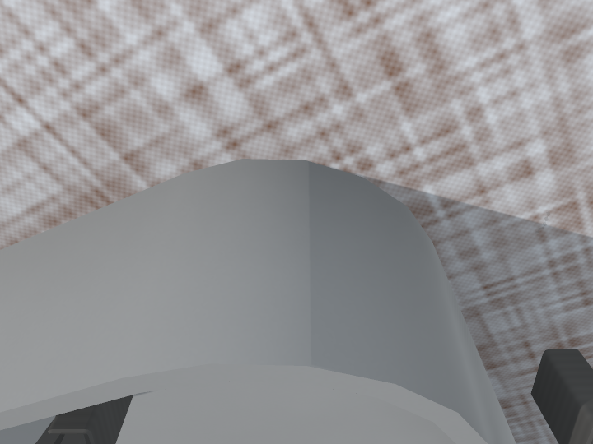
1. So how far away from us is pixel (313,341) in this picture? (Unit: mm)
74 mm
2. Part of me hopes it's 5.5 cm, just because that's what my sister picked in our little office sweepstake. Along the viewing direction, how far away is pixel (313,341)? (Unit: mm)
74 mm
